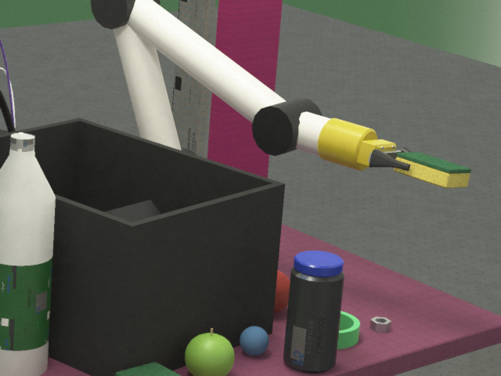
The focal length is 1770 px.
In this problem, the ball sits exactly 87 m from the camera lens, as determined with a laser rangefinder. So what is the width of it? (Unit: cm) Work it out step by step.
87 m can't be right, so I'll go by the picture.
Depth ~ 237.8 cm
Edge pixels: (244, 330), (264, 350)
Size in pixels = sqrt((264 - 244)**2 + (350 - 330)**2) = 28 px
Real size = depth * size in pixels / focal length = 237.8 * 28 / 1770 = 3.8 cm
